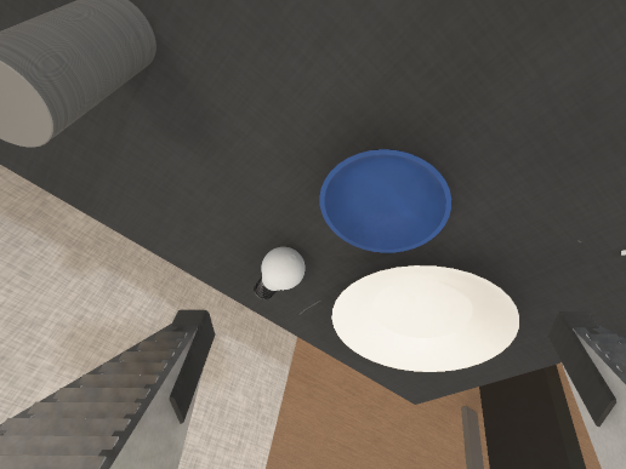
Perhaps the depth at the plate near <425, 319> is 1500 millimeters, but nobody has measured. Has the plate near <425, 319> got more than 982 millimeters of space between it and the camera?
nope

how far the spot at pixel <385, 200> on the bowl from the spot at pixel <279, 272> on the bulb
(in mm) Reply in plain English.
A straight line from the spot at pixel <385, 200> on the bowl to the spot at pixel <279, 272> on the bulb would be 90 millimeters long.

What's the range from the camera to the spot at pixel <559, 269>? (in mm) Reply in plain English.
Along the camera's viewing axis, the spot at pixel <559, 269> is 264 millimeters out.

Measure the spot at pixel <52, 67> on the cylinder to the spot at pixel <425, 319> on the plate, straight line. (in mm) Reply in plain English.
The distance from the spot at pixel <52, 67> on the cylinder to the spot at pixel <425, 319> on the plate is 291 millimeters.

